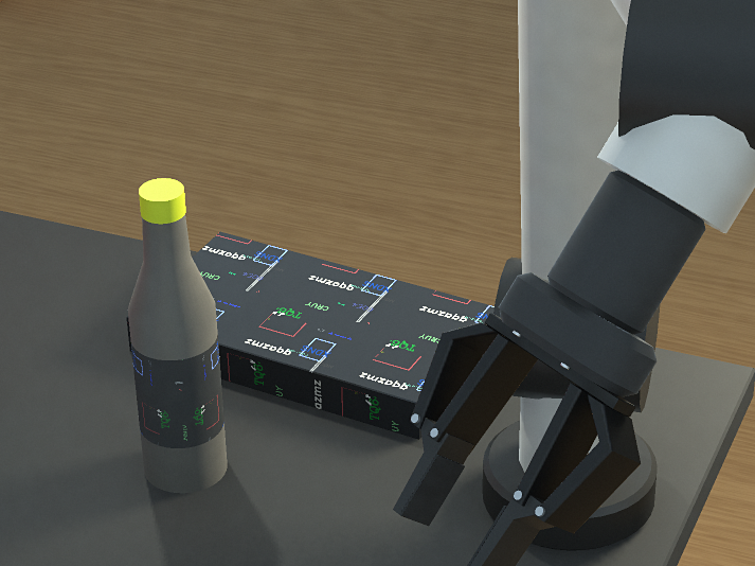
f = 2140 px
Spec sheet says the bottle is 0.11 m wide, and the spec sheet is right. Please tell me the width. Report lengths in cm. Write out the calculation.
Physical size = 11.0 cm (your figure)
There's nothing to calculate: the width is 11.0 cm.
